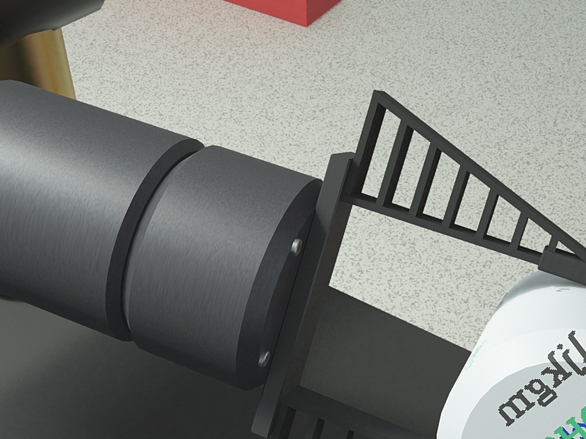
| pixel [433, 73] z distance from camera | 1825 millimetres. |
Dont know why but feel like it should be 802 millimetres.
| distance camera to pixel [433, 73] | 1825 millimetres. |
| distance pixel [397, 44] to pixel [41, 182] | 1690 millimetres. |
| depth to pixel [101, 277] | 272 millimetres. |
